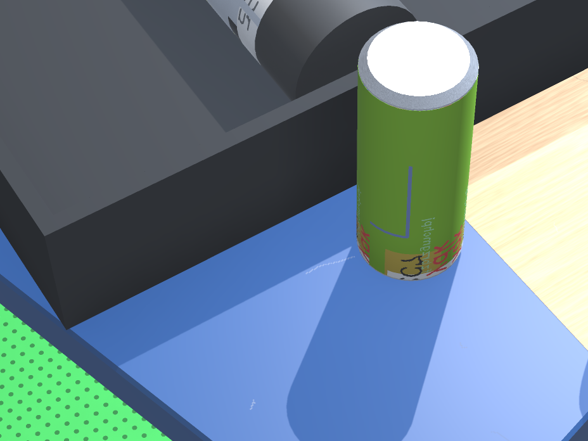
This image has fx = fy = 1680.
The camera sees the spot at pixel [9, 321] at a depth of 1.758 m.
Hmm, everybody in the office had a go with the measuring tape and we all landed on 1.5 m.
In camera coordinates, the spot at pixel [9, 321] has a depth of 1.5 m.
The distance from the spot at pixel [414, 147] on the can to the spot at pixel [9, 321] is 0.924 m.
